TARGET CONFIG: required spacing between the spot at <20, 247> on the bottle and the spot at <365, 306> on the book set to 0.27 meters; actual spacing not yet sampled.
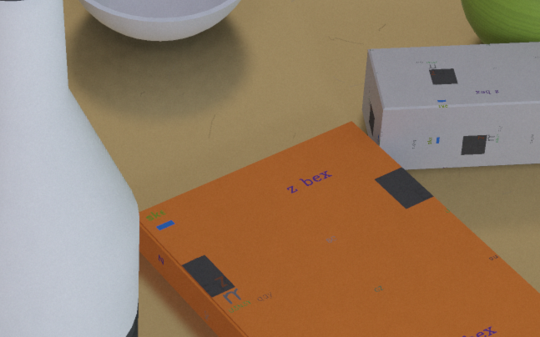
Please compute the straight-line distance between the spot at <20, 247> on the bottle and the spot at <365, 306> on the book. About 0.28 meters
